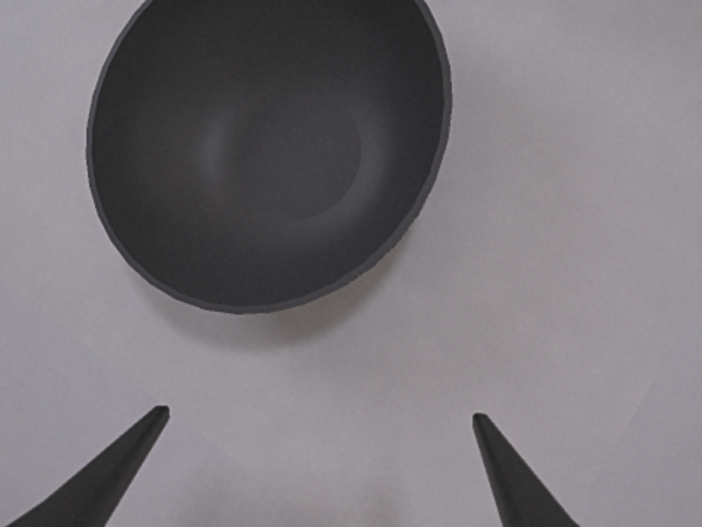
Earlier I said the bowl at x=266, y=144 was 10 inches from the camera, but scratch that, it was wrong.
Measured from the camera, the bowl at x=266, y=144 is 11.3 inches away.
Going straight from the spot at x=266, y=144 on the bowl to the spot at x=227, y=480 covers 6.4 inches.
